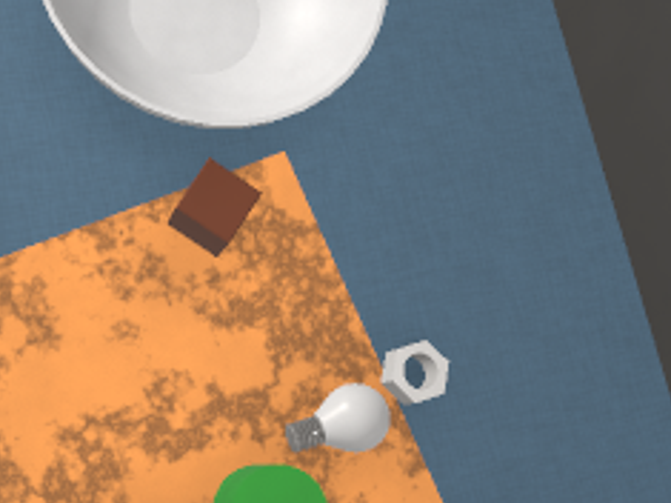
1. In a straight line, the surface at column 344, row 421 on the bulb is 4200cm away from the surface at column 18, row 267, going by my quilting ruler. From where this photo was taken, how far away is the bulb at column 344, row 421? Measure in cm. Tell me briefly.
Maybe 46.8cm.
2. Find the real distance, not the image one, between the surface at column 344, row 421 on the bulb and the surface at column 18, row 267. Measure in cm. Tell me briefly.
4200cm can't be right. It looks like about 19.7cm.
